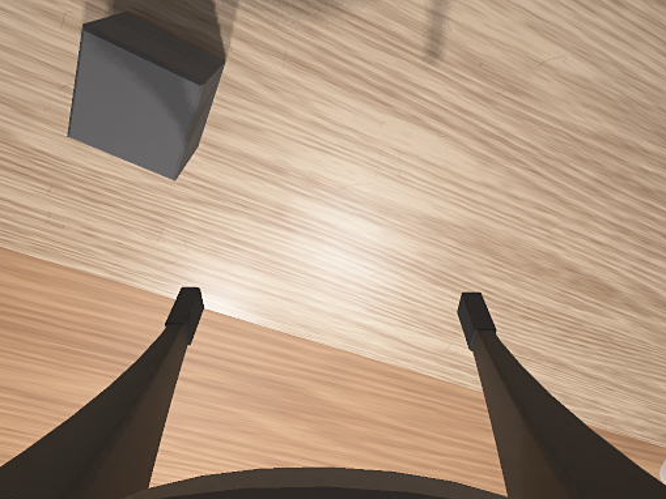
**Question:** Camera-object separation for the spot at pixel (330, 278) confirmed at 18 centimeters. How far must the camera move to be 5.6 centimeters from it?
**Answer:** Going by the figure you gave, it's 12.4 centimeters.

